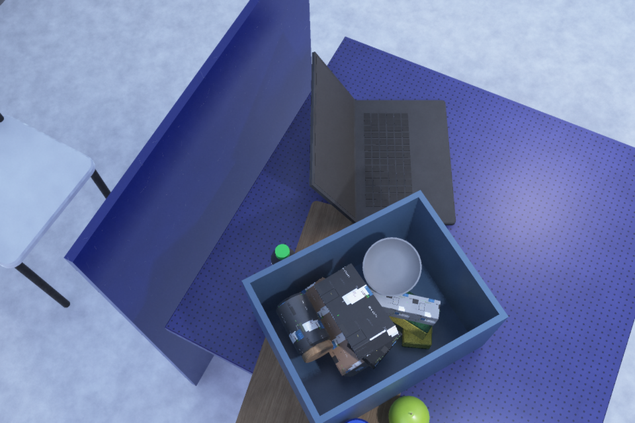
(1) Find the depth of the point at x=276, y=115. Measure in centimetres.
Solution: 185.5 cm
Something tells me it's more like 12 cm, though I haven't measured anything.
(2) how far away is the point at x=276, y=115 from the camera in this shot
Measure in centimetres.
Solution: 185.5 cm
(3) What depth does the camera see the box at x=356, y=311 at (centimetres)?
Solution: 119 cm
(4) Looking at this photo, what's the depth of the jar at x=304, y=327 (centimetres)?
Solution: 126.1 cm
